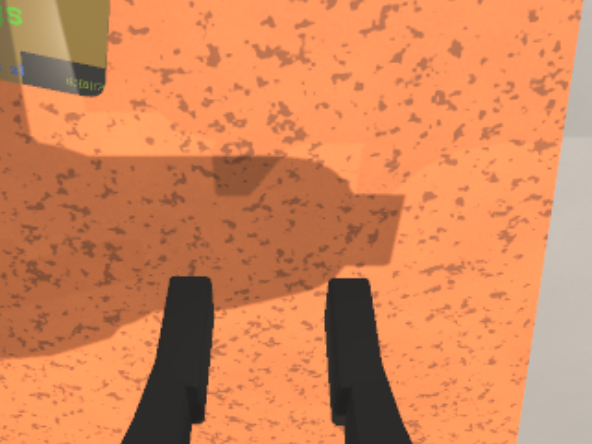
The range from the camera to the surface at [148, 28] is 10.3 centimetres.
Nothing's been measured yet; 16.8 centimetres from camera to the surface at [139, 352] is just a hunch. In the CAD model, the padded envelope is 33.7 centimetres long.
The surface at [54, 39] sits 10.3 centimetres from the camera.
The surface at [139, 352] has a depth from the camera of 17 centimetres.
